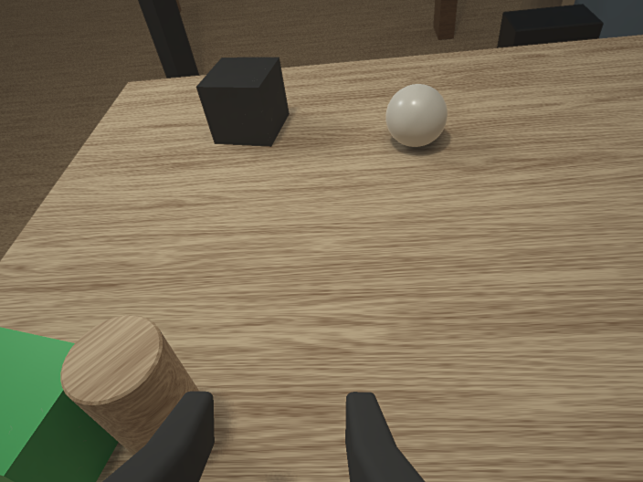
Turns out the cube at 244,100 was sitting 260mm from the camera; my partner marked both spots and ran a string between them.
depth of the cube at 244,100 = 260mm.
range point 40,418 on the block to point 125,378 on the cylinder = 32mm.
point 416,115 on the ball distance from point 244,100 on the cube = 99mm.
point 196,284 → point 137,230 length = 57mm.
